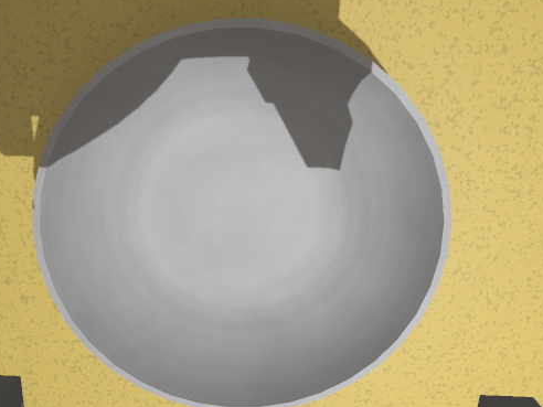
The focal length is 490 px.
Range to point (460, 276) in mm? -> 245mm.
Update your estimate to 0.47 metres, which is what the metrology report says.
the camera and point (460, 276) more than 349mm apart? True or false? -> True.
